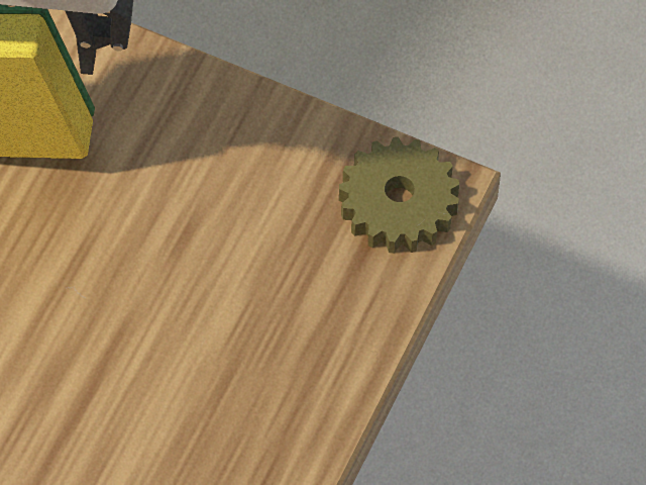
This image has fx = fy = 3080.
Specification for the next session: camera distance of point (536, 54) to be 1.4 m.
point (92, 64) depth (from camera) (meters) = 1.4
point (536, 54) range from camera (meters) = 2.3
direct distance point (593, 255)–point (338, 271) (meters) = 0.7
